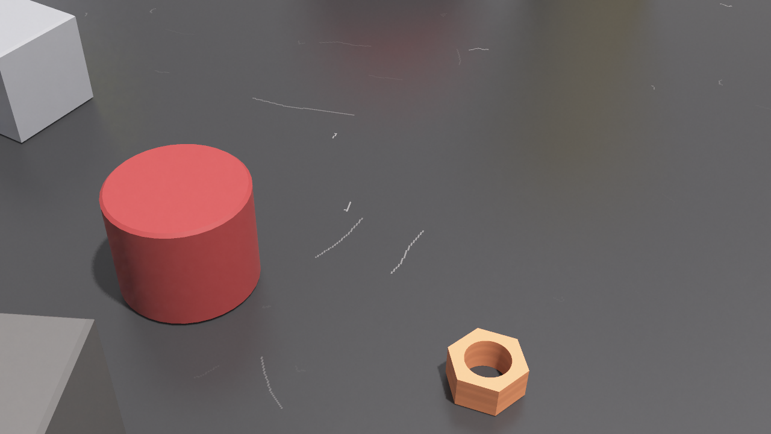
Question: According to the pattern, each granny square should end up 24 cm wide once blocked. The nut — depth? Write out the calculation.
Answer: Real size: about 1.8 cm
Opposite edges: (446, 360), (526, 383)
Size in pixels = sqrt((526 - 446)^2 + (383 - 360)^2) = 83 px
Focal length: about 900 px
Distance = focal length * real size / size in pixels = 900 * 1.8 / 83 = 19.5 cm
